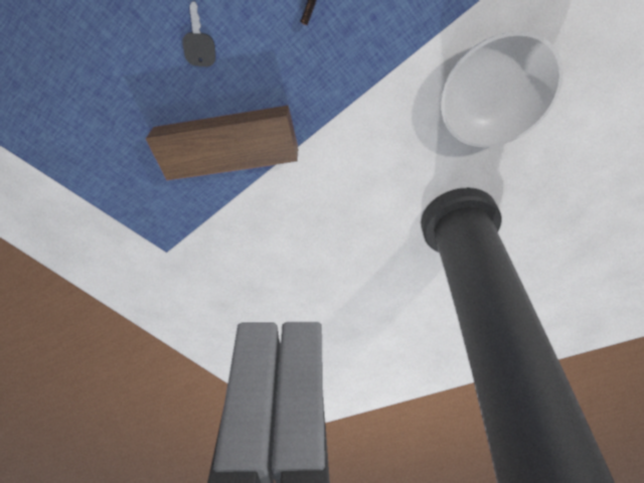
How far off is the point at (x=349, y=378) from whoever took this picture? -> 28.8 inches.
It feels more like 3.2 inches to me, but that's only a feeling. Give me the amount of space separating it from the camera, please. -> 28.8 inches.
